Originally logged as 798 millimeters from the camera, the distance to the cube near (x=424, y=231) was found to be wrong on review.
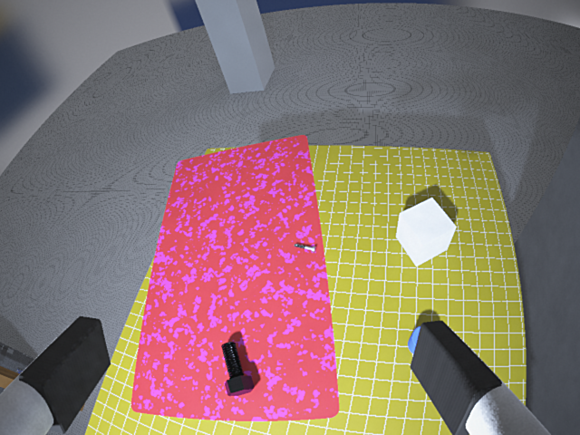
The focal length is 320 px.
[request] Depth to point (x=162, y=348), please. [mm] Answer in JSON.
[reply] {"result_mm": 409}
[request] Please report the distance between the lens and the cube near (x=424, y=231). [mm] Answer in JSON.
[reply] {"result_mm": 388}
